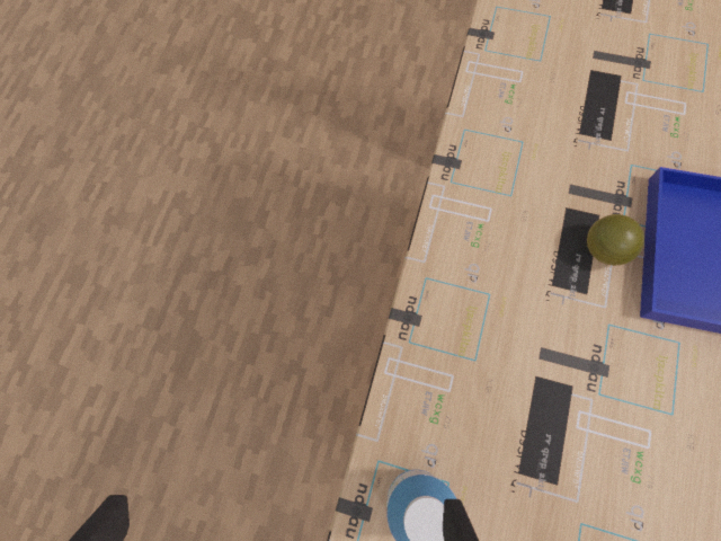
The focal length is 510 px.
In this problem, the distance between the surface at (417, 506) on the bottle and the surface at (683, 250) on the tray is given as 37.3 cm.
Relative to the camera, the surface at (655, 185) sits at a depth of 50.9 cm.
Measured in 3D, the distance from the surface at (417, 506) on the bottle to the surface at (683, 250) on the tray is 37.3 cm.
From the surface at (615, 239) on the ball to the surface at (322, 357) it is 97.1 cm.
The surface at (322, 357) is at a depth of 133.6 cm.
